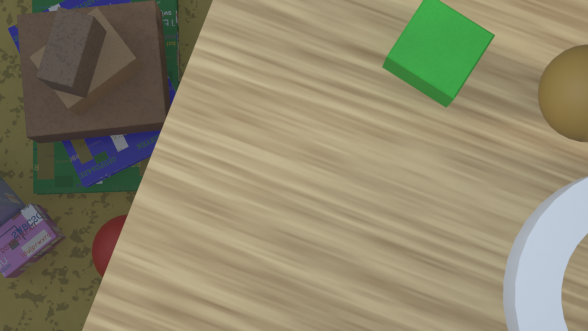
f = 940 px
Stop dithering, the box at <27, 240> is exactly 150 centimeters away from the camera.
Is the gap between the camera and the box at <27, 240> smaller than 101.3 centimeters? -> No.
